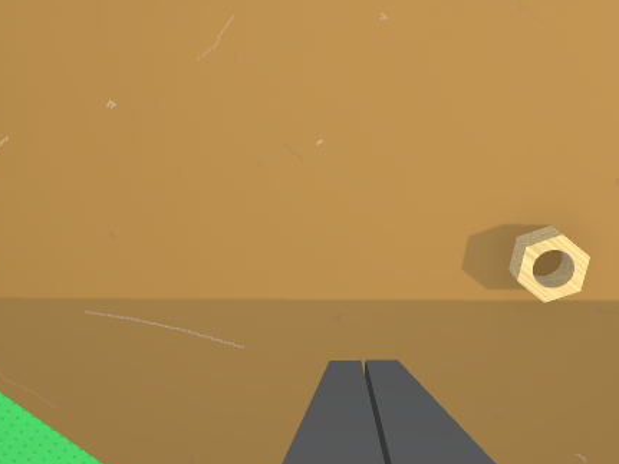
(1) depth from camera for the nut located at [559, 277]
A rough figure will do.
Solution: The nut located at [559, 277] has a depth from the camera of 0.15 m.
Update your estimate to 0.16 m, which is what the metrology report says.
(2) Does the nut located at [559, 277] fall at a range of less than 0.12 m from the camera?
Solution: no
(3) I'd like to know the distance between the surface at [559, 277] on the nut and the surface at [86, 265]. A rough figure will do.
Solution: Straight-line distance, the surface at [559, 277] on the nut to the surface at [86, 265]: 0.14 m.
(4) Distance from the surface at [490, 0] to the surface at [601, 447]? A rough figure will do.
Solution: The distance from the surface at [601, 447] to the surface at [490, 0] is 0.14 m.
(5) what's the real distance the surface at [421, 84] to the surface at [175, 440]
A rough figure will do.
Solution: Straight-line distance, the surface at [421, 84] to the surface at [175, 440]: 0.13 m.
